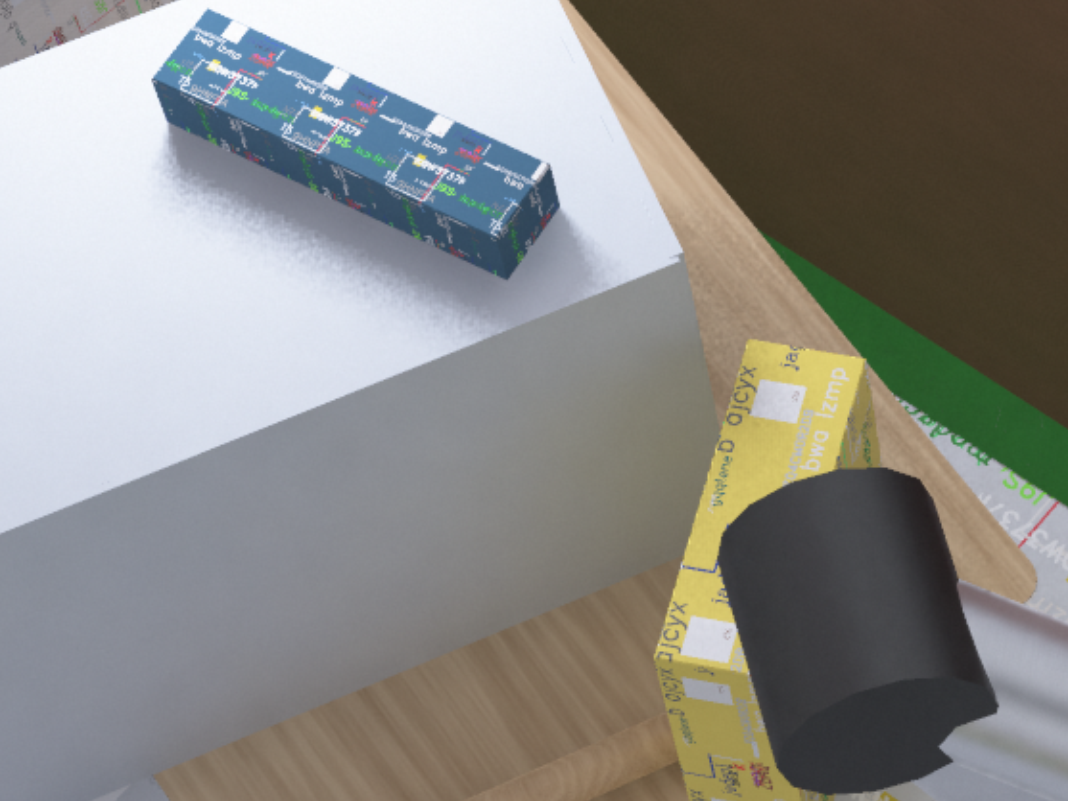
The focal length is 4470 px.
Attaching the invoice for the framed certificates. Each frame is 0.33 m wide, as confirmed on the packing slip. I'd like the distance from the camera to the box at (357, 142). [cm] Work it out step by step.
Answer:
Actual size ≈ 20.0 cm
Endpoints: (171, 56), (543, 229)
Size in the image = √((543 − 171)² + (229 − 56)²) = 410 px
Depth = focal length × actual size ÷ size in the image = 4470 × 20.0 ÷ 410 = 218.0 cm
